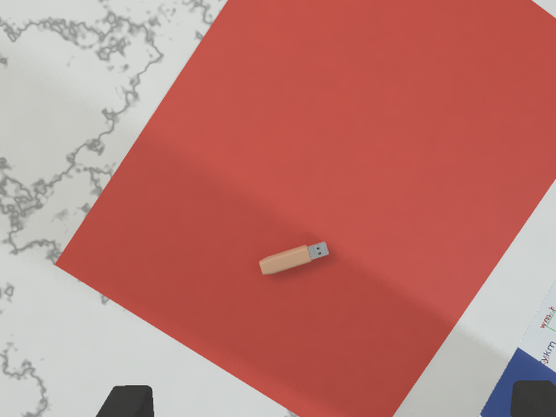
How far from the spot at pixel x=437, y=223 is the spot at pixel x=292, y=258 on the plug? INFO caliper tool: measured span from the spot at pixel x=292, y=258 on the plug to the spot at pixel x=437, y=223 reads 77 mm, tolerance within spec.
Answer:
77 mm
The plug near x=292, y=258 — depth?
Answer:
212 mm
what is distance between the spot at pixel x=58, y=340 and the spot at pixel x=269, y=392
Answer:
109 mm
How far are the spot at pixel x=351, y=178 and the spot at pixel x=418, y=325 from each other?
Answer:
84 mm
